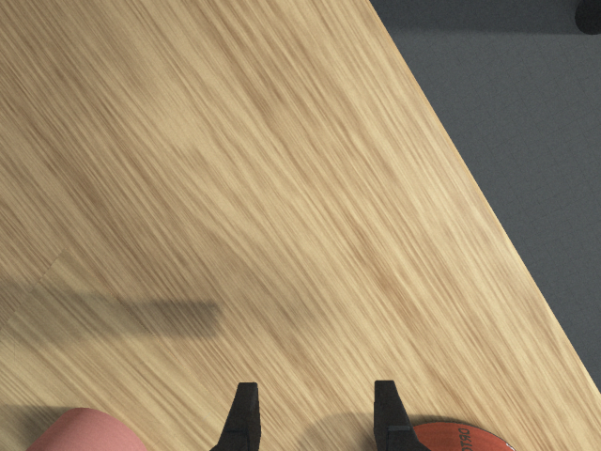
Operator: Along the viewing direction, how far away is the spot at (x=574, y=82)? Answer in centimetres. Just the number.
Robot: 82.1
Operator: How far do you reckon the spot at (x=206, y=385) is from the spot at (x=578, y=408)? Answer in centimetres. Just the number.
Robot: 22.4
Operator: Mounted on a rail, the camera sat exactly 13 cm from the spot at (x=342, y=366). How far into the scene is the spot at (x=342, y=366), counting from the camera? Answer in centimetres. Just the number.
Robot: 13
